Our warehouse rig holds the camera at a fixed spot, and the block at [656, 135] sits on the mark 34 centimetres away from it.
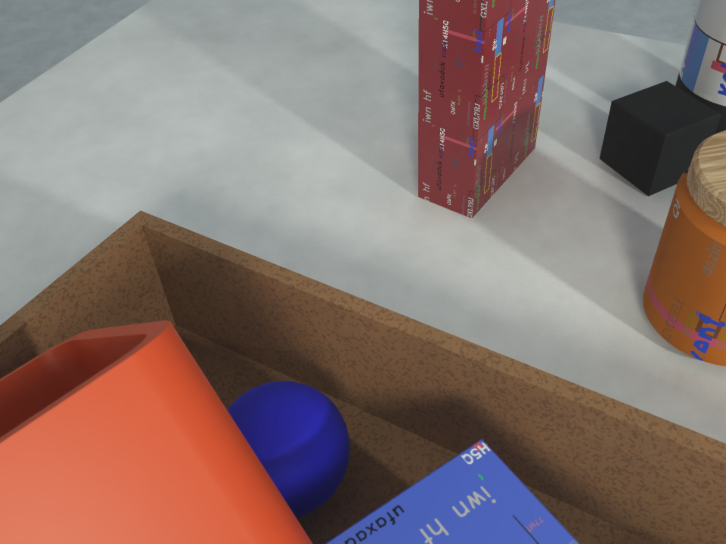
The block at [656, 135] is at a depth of 34 centimetres.
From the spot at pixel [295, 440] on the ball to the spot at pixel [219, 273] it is 7.3 centimetres.
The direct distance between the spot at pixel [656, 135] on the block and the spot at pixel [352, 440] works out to 20 centimetres.
